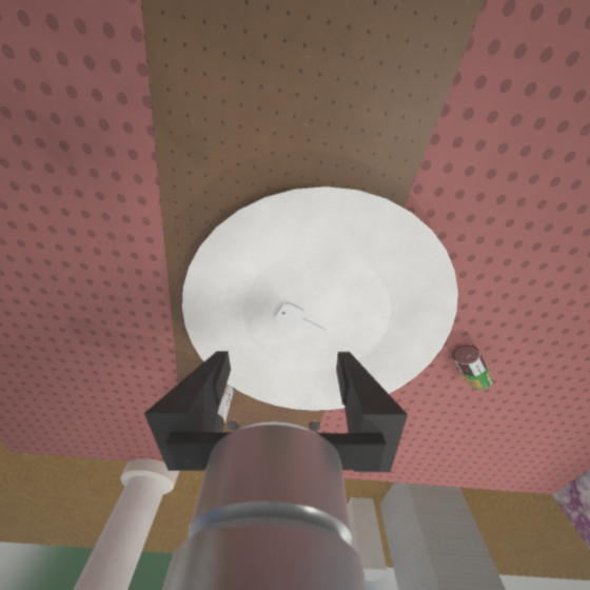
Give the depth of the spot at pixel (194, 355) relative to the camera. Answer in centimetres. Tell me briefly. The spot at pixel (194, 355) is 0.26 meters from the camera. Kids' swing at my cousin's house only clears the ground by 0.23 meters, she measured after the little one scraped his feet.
From what you told me, 26 cm.

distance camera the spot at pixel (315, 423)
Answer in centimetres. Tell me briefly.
8.9 cm from the camera.

